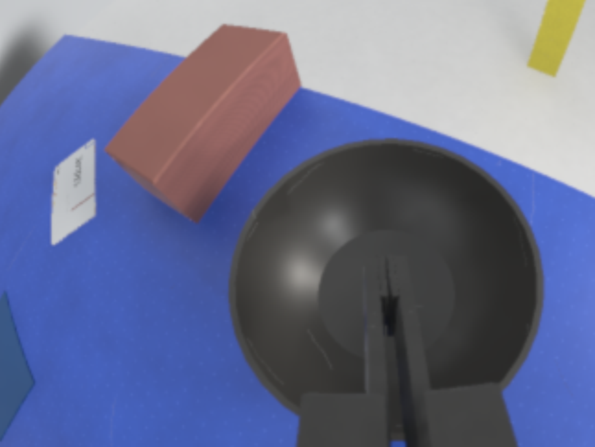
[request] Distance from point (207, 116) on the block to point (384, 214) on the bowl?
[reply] ~4 inches.
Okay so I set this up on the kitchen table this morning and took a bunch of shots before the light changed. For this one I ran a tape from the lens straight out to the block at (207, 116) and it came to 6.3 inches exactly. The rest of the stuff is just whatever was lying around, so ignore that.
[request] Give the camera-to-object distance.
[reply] 6.3 inches.
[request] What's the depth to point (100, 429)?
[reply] ~6 inches.
